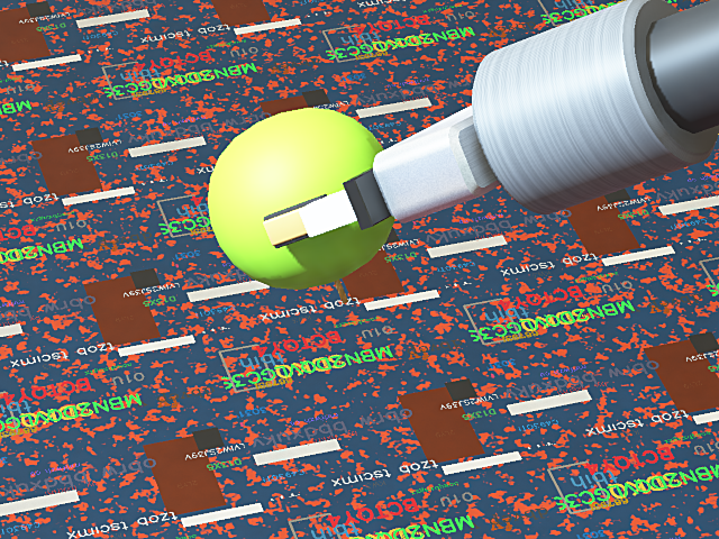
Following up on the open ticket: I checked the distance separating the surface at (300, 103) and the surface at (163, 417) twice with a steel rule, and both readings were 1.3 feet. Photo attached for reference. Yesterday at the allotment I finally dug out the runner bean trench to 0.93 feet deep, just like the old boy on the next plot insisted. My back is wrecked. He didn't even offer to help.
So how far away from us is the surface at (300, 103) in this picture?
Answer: around 8.4 feet
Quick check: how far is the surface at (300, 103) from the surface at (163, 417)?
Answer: 1.3 feet
